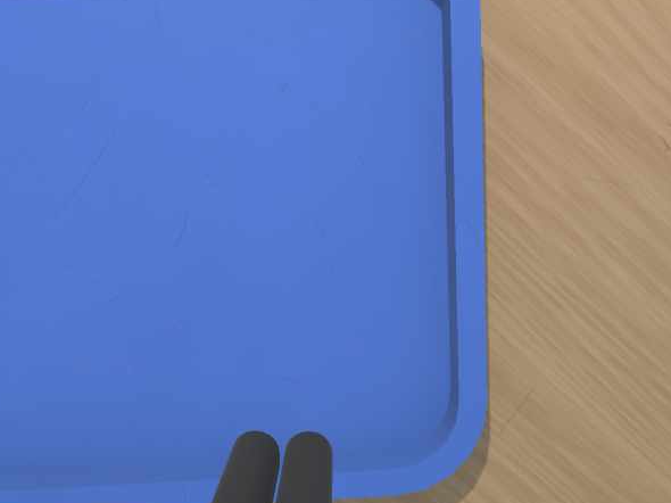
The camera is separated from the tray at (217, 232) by 165 mm.
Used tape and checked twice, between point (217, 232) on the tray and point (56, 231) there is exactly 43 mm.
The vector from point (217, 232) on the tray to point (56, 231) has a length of 43 mm.
